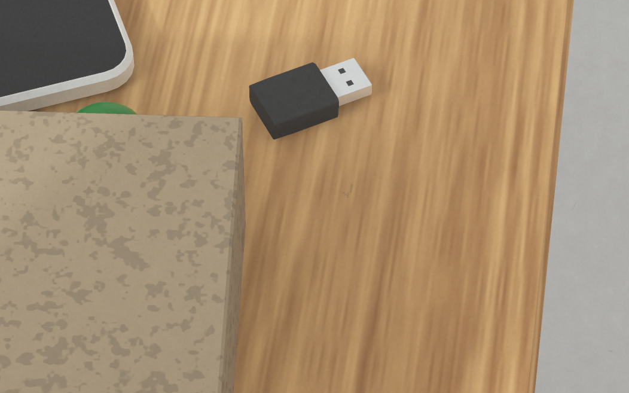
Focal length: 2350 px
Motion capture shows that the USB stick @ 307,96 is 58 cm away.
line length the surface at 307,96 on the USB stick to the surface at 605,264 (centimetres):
82.6
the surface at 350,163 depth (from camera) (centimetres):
57.5
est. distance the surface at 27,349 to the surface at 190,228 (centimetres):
4.6
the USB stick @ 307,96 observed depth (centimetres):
58
